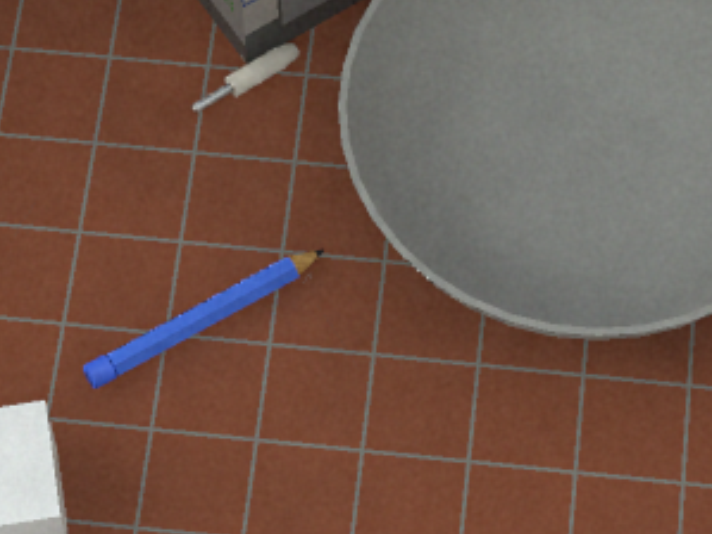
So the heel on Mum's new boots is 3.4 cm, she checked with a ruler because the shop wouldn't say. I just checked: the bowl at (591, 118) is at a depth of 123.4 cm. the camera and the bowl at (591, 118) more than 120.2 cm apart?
Yes.

